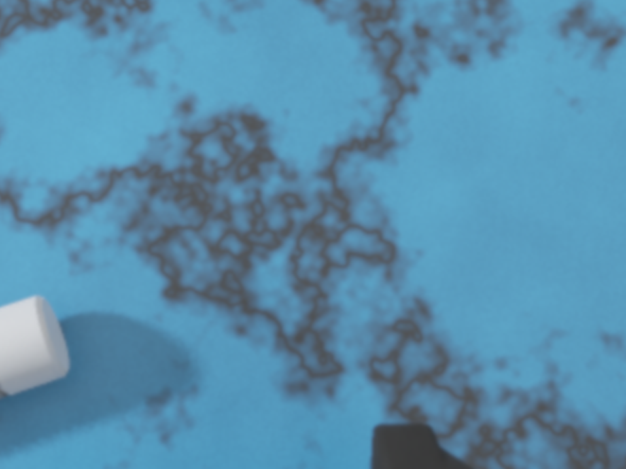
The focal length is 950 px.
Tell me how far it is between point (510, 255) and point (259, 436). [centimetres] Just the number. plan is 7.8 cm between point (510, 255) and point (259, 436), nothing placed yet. 6.2
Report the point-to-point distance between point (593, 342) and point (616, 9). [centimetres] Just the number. 7.1
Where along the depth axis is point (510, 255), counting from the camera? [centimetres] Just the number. 19.6
